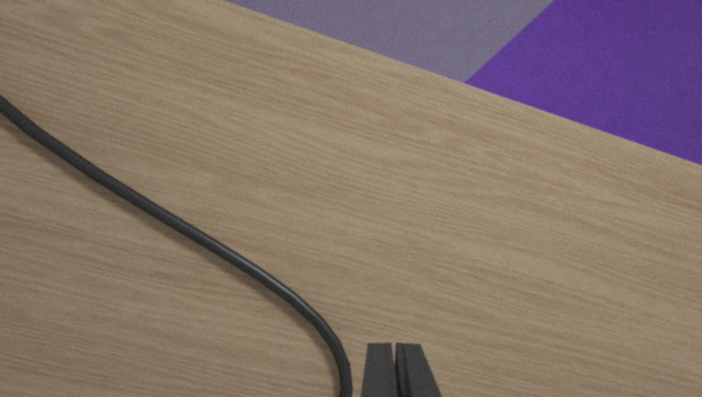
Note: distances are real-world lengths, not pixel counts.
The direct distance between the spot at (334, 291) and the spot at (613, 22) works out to 1539 mm.
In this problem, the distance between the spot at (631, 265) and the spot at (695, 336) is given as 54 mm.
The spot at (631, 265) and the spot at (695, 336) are 54 mm apart.
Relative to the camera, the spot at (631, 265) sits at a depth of 239 mm.
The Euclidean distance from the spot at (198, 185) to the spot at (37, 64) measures 90 mm.
